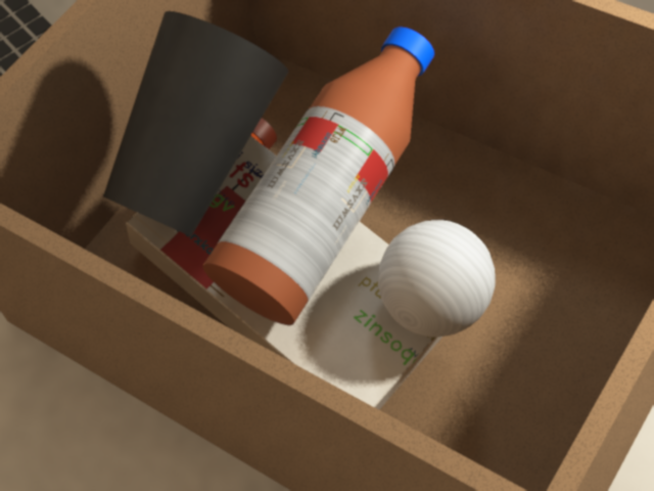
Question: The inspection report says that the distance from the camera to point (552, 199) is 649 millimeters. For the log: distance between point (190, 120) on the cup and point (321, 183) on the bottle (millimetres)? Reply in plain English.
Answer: A straight line from point (190, 120) on the cup to point (321, 183) on the bottle would be 68 millimeters long.

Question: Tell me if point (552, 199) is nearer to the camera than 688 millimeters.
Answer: Yes.

